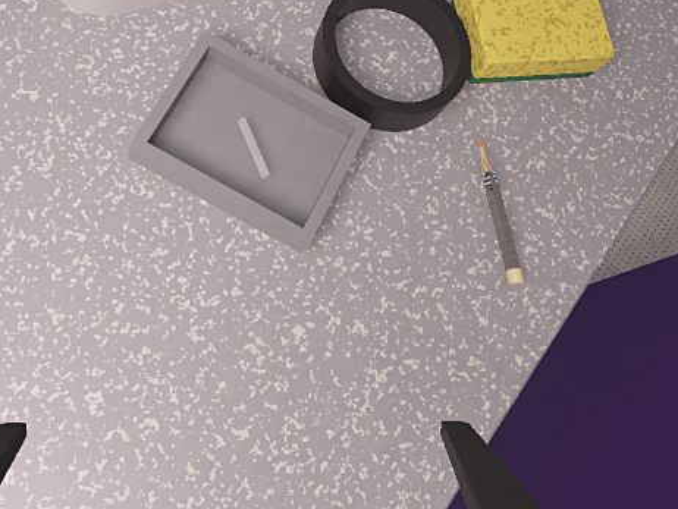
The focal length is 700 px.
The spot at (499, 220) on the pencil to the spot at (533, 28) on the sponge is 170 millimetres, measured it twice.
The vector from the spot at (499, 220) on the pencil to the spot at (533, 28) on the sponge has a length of 170 millimetres.
